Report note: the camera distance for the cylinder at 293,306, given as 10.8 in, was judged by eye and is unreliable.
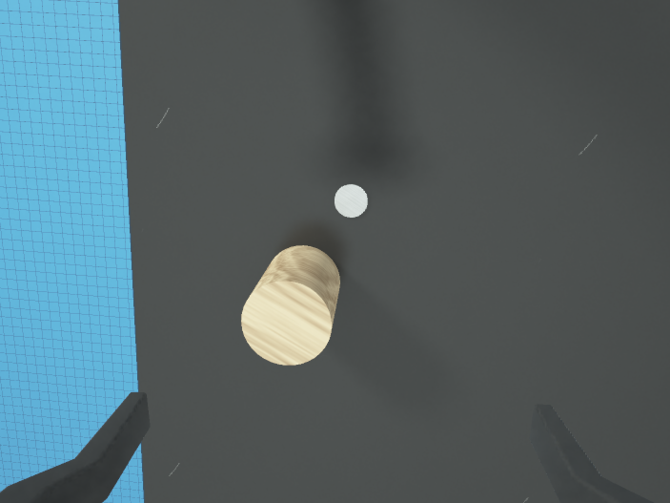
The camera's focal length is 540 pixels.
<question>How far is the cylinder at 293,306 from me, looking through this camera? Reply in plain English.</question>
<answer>I'd say 12.9 in.</answer>
